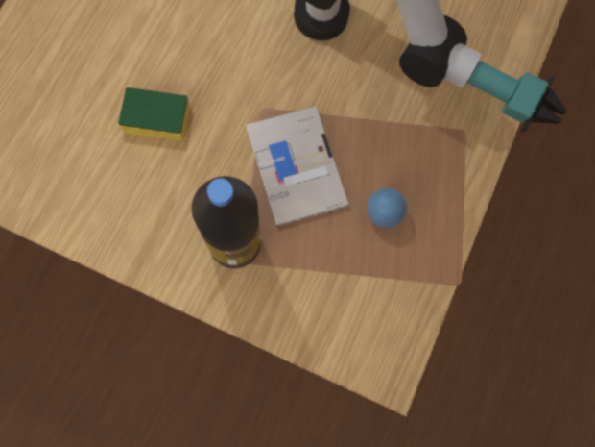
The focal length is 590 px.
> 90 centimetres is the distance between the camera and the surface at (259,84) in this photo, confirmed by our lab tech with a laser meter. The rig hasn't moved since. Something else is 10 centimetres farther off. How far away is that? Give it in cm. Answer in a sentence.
It works out to 100 centimetres.
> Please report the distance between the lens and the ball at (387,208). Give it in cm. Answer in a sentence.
That's 81 centimetres.
